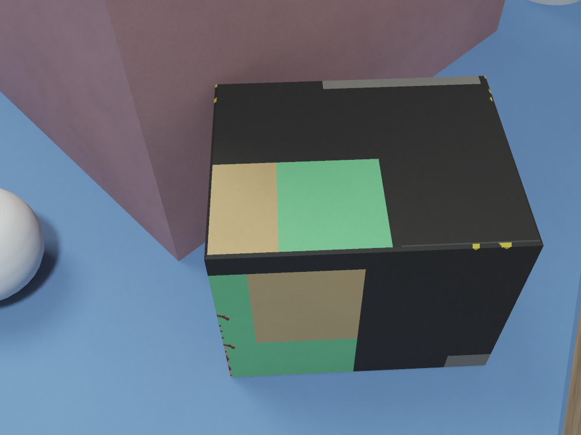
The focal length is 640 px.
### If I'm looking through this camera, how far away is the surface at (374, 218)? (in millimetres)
approx. 159 mm

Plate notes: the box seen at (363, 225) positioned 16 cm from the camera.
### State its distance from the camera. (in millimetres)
160 mm

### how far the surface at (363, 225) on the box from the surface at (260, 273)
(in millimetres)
approx. 29 mm

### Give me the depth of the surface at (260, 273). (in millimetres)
approx. 161 mm

